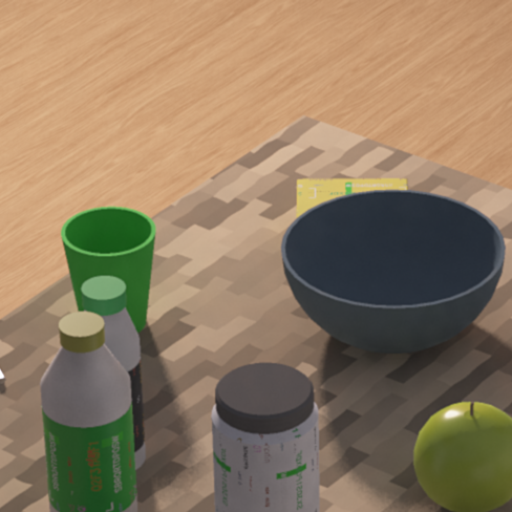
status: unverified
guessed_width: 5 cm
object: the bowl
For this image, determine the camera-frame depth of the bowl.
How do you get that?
True size ≈ 15.8 cm
Edges: (284, 271), (502, 271)
Size in pixels = 502 - 284 = 218 px
Focal length ≈ 3060 px
Distance from the camera = focal length · true size / size in pixels = 3060 · 15.8 / 218 = 221.8 cm
